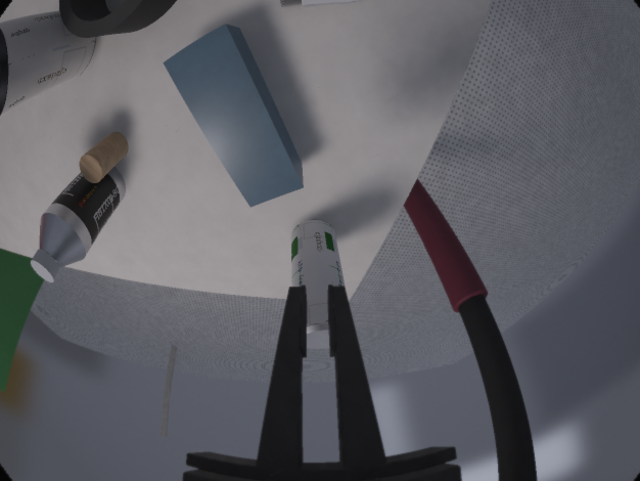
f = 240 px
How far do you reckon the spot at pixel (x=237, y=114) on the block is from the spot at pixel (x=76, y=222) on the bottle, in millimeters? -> Around 175 mm
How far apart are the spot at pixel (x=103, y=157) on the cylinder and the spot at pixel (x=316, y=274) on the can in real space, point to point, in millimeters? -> Around 228 mm
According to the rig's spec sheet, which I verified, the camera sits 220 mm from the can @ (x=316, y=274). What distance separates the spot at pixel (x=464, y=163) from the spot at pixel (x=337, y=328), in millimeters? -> Around 1275 mm
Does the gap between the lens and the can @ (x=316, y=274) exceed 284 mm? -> No
